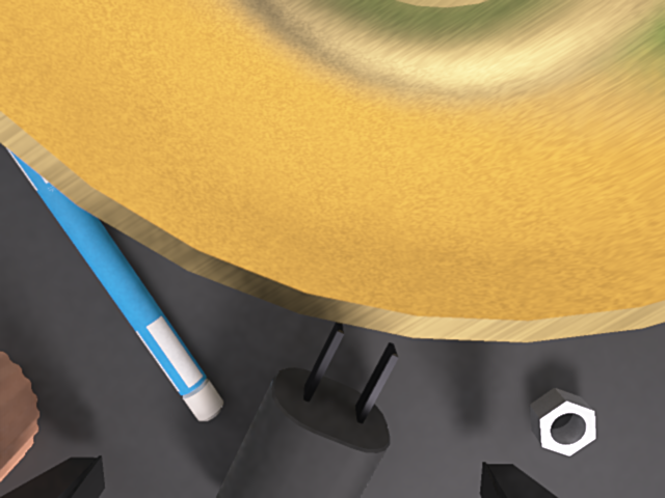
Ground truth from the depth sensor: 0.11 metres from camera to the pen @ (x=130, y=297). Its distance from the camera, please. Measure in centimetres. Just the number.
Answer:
11
